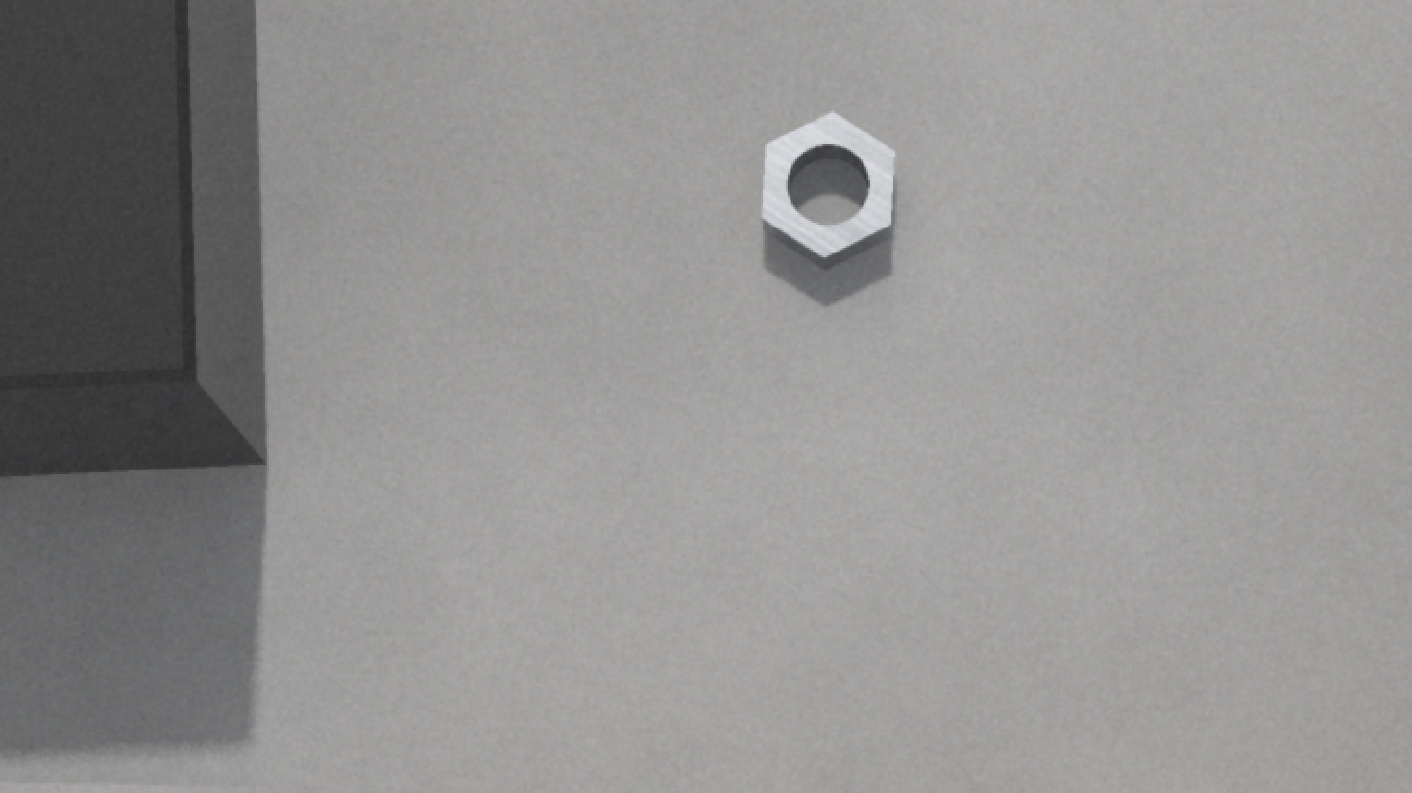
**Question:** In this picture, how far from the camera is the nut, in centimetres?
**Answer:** It's about 46.9 centimeters away.

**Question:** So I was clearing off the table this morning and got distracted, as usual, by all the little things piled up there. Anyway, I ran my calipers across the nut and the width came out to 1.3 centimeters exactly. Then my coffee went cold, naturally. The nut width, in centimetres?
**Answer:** No need to estimate: it's 1.3 centimeters.

